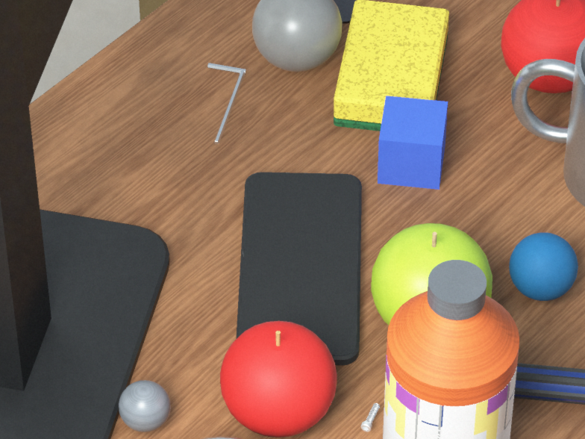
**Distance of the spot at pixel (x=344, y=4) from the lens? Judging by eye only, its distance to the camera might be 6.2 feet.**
5.5 feet or so.

